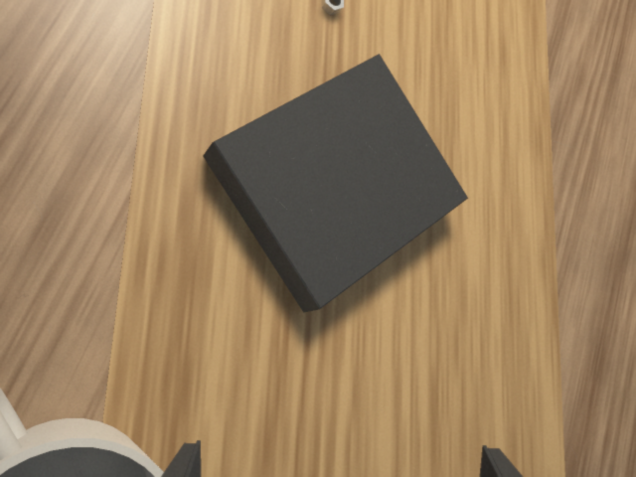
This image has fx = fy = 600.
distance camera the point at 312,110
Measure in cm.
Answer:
33.9 centimetres.
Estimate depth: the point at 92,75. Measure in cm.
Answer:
32 centimetres.
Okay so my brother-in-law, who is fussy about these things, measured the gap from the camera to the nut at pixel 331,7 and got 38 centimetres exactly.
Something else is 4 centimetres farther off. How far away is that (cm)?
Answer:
42 centimetres.
